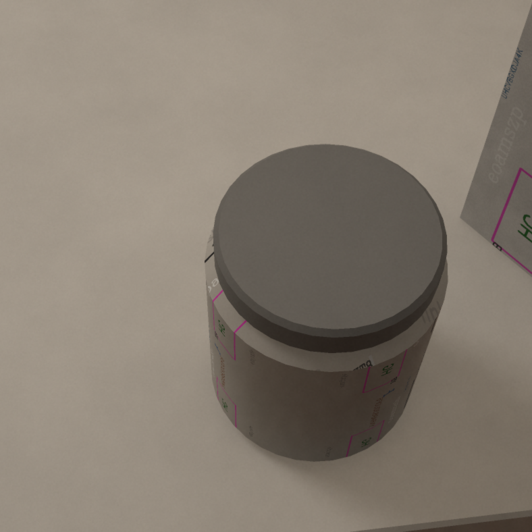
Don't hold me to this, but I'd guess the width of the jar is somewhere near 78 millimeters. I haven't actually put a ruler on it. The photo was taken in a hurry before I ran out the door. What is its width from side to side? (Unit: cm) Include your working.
Distance ≈ 33.1 cm
Endpoints: (207, 305), (444, 299)
Span in the image = √((444 - 207)² + (305 - 299)²) = 237 px
Focal length ≈ 940 px
Real span = distance × span in the image / focal length = 33.1 × 237 / 940 = 8.3 cm
